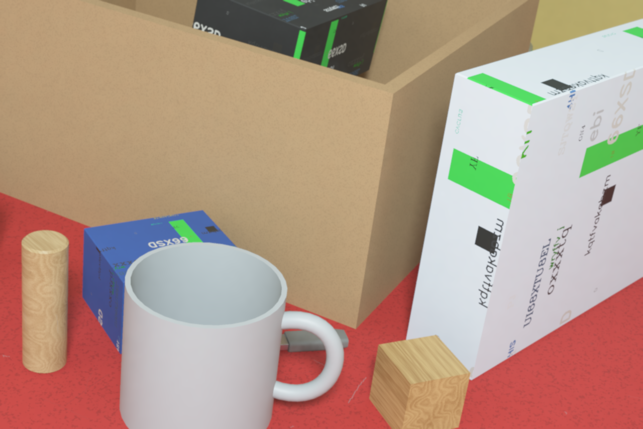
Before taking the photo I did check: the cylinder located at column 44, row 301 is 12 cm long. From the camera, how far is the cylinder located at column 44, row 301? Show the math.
Actual size ≈ 12.0 cm (from the question)
Opposite edges: (45, 230), (45, 373)
Apparent size = 373 − 230 = 143 px
Focal length ≈ 1120 px
Depth = focal length × actual size ÷ apparent size = 1120 × 12.0 ÷ 143 = 94.0 cm
